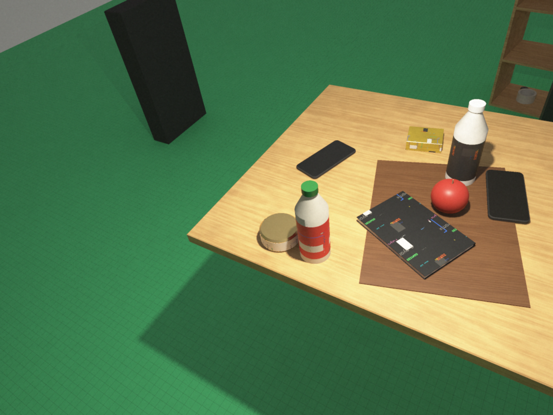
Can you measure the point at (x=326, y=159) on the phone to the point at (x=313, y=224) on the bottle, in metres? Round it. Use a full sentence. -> The point at (x=326, y=159) on the phone and the point at (x=313, y=224) on the bottle are 0.34 metres apart.
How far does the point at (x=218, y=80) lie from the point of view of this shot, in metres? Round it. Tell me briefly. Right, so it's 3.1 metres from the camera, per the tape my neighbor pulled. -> The depth of the point at (x=218, y=80) is 3.1 metres.
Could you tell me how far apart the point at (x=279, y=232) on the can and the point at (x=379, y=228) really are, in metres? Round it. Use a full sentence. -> Between the point at (x=279, y=232) on the can and the point at (x=379, y=228), the distance is 0.2 metres.
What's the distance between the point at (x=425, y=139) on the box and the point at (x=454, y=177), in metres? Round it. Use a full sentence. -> Taking depth into account, the point at (x=425, y=139) on the box and the point at (x=454, y=177) are 0.15 metres apart.
